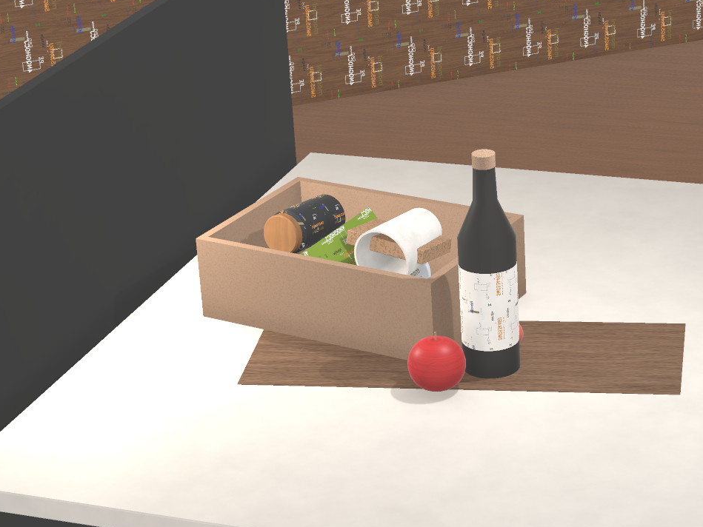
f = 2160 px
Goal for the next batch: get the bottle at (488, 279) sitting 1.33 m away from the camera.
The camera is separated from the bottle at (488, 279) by 2.77 m.
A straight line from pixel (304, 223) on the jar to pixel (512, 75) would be 3.25 m long.
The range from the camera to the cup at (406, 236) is 2.94 m.
